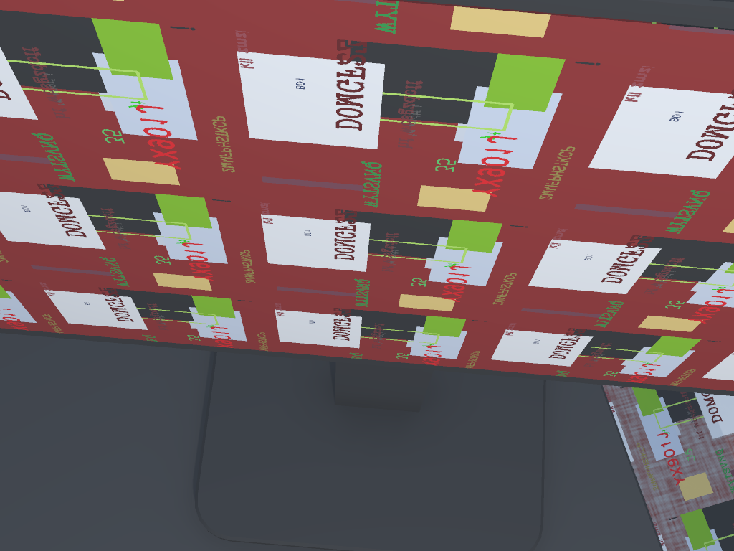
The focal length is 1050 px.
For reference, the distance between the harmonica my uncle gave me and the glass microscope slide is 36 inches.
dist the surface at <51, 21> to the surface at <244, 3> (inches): 2.1
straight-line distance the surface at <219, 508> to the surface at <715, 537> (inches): 42.1
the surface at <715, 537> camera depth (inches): 59.6
